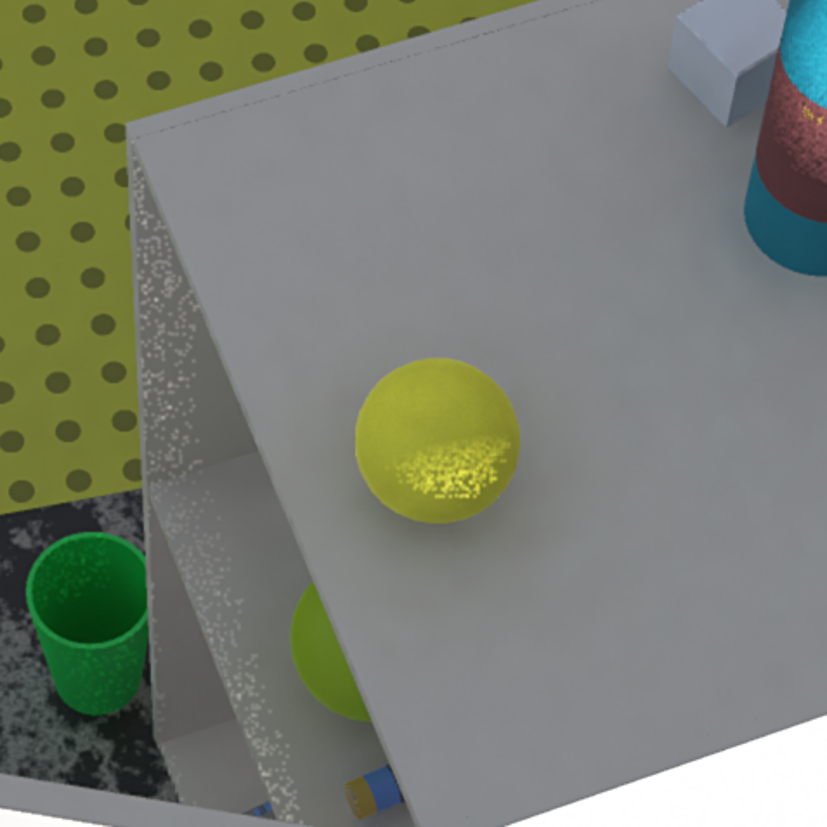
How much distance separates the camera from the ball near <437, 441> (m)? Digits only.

1.31

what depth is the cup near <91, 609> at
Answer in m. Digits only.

1.98

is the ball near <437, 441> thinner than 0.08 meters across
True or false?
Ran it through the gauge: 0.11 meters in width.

false

